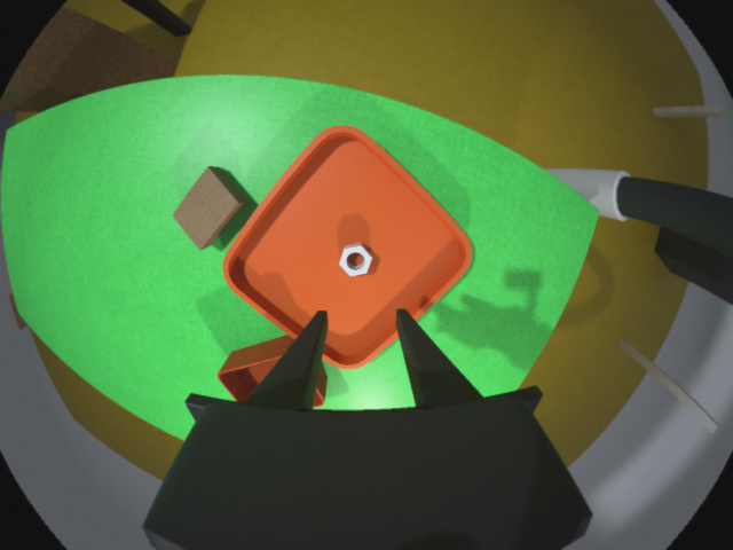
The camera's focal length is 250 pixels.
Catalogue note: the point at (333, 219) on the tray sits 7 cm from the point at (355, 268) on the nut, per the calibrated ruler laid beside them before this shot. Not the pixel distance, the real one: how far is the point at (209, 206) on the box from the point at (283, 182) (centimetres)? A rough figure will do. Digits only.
11
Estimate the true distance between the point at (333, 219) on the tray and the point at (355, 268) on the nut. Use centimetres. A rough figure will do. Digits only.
7
